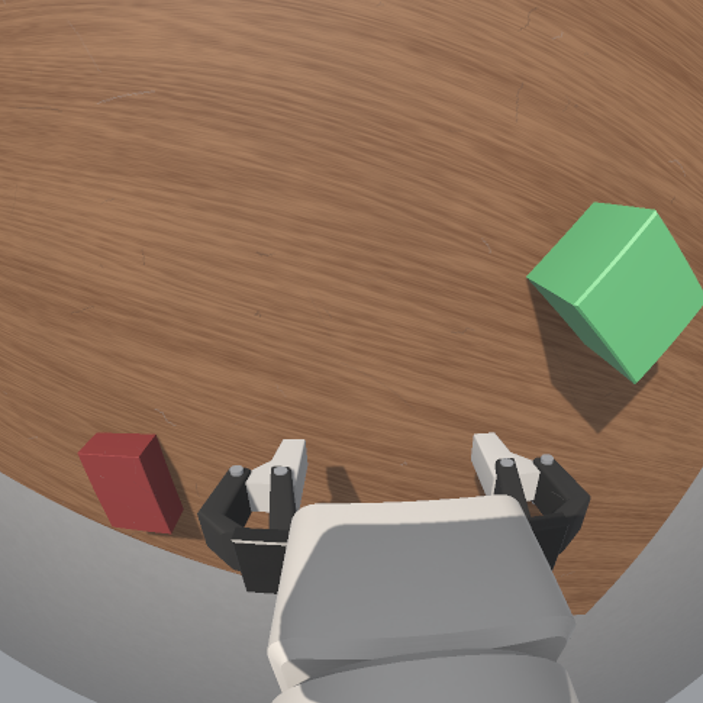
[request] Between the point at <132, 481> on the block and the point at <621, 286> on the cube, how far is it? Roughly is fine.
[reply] 23 centimeters.
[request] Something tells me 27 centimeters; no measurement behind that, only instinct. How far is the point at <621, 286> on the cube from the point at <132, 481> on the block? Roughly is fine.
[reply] 23 centimeters.
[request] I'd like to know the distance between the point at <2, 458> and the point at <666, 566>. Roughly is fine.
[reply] 232 centimeters.
